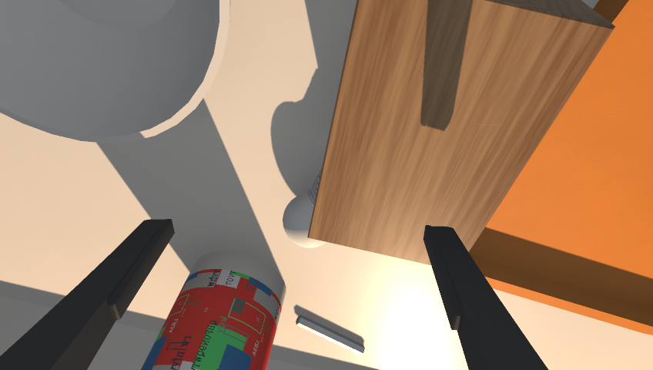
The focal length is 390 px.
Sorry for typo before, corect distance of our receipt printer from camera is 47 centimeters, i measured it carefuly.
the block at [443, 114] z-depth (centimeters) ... 9.8
